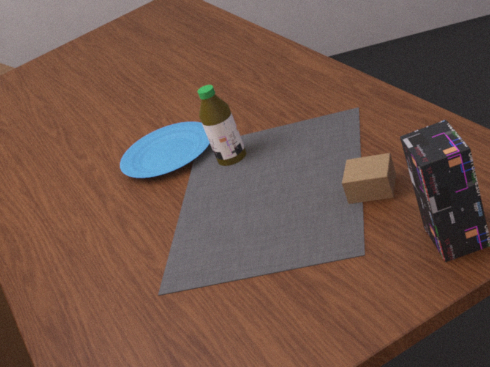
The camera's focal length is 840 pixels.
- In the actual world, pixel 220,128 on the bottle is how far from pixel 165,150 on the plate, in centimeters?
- ~21.3 centimetres
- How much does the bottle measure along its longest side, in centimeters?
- ~15.8 centimetres
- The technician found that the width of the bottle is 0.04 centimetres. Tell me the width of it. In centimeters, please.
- That 0.04 centimetres doesn't fit this picture. I'd estimate 5.8 centimetres.
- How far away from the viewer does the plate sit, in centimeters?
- ~171.7 centimetres
